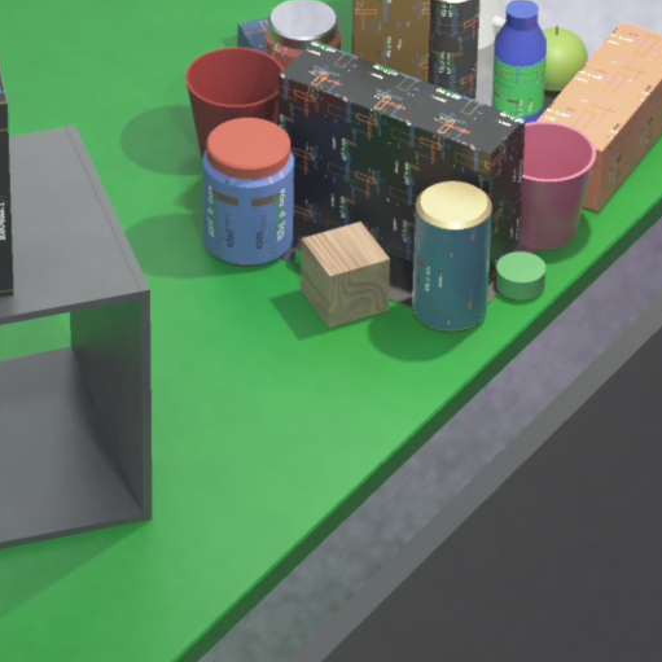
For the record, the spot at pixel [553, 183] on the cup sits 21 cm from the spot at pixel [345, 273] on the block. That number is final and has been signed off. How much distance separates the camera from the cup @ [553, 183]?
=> The cup @ [553, 183] sits 435 cm from the camera.
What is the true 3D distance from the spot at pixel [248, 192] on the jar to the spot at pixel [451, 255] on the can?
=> A straight line from the spot at pixel [248, 192] on the jar to the spot at pixel [451, 255] on the can would be 20 cm long.
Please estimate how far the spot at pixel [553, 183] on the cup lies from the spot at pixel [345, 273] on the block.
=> The direct distance between the spot at pixel [553, 183] on the cup and the spot at pixel [345, 273] on the block works out to 21 cm.
